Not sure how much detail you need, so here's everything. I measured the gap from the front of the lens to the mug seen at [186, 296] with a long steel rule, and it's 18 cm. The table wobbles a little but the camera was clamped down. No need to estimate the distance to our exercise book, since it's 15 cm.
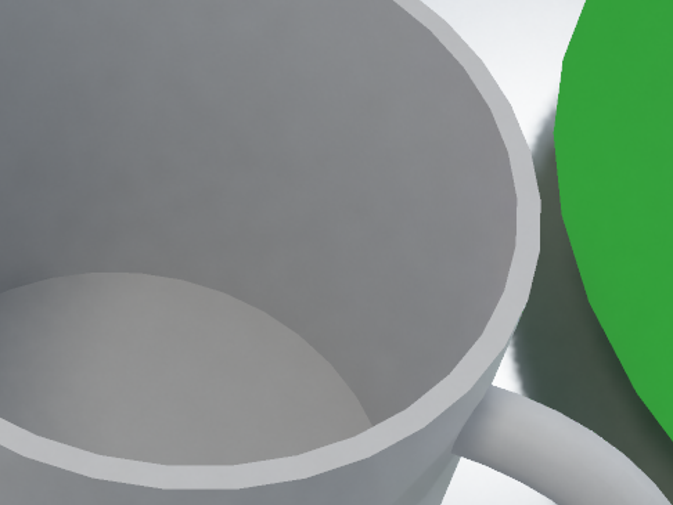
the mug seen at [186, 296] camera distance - 18 cm
